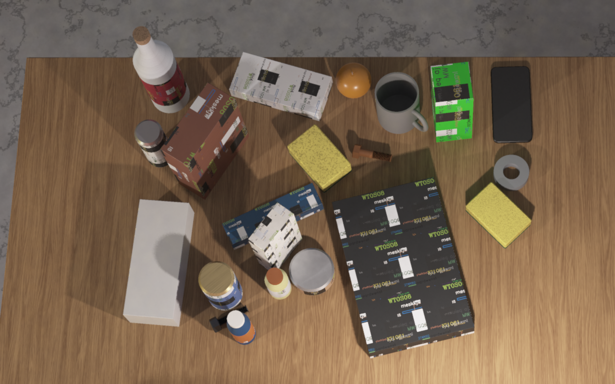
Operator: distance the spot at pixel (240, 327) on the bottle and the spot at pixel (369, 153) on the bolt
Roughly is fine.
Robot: Around 0.4 meters, point to point.
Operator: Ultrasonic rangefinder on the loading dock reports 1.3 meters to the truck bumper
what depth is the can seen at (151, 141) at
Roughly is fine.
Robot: Roughly 2.8 meters.
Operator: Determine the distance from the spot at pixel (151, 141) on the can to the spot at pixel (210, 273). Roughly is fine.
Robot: I'd say 0.3 meters.
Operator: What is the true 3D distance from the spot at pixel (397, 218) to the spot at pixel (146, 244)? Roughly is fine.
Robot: I get 0.5 meters.
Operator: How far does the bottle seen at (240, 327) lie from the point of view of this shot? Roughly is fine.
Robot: Looks like 2.7 meters.
